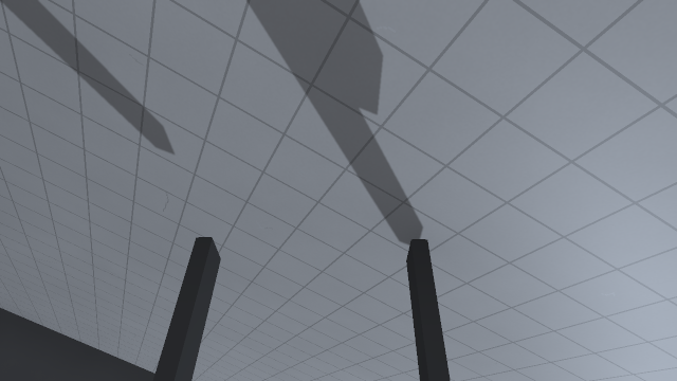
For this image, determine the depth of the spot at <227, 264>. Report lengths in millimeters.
189 mm

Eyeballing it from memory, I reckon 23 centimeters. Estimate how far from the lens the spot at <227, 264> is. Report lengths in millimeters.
189 mm

